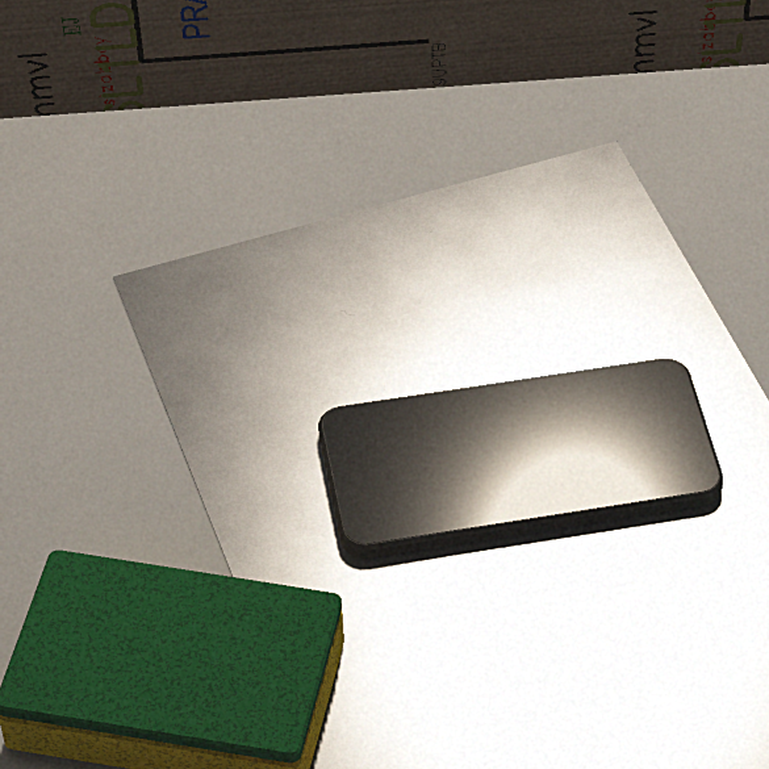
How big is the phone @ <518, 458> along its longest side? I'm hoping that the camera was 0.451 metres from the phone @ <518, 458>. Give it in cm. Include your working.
Depth ≈ 107.8 cm
Edge pixels: (329, 486), (705, 427)
Size in the image = √((705 - 329)² + (486 - 427)²) = 381 px
Focal length ≈ 2770 px
Real size = depth · size in the image / focal length = 107.8 · 381 / 2770 = 14.8 cm
